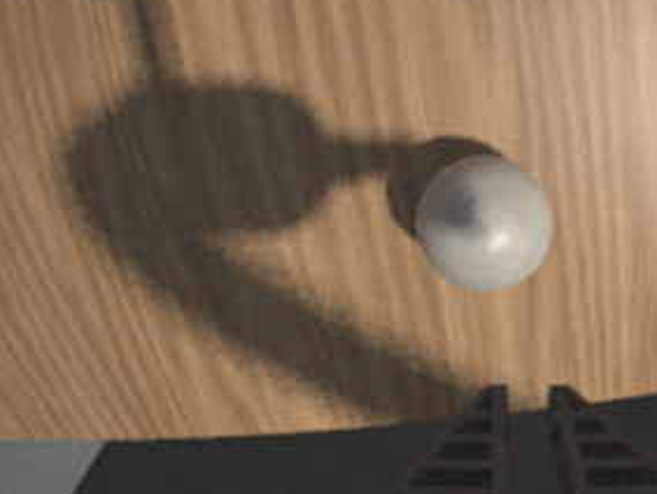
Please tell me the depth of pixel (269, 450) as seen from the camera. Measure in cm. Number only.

72.9

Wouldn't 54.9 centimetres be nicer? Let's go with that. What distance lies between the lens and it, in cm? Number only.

72.9

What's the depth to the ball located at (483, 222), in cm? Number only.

20.2

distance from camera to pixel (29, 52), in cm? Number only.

27.5

